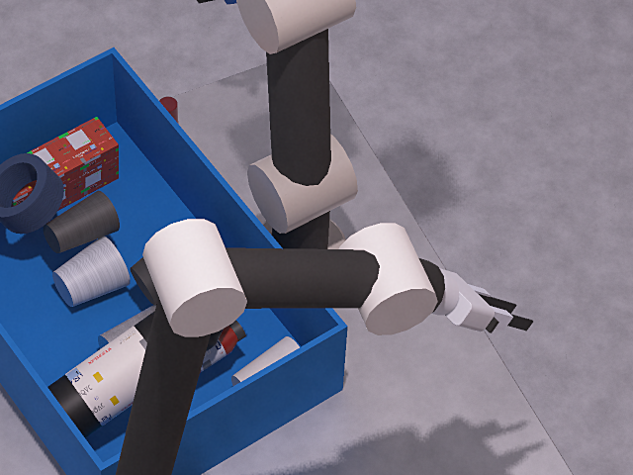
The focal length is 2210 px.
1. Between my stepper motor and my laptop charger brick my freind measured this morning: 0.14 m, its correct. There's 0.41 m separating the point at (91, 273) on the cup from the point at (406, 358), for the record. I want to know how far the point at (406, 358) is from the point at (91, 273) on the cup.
0.41 m
